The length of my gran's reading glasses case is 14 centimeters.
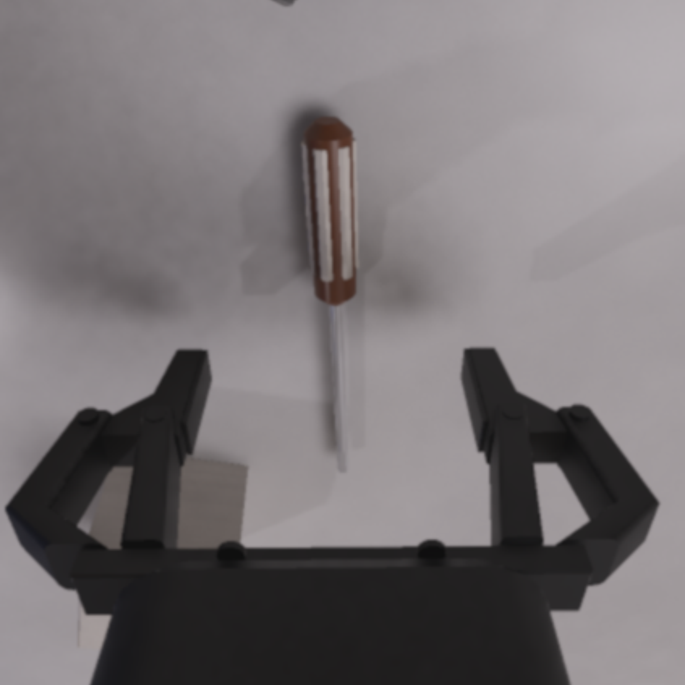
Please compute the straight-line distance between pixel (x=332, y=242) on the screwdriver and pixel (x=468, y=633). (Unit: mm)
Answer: 95 mm
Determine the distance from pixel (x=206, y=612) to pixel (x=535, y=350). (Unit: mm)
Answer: 133 mm
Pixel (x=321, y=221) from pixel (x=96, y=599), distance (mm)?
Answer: 93 mm
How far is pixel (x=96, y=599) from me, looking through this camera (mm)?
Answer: 120 mm
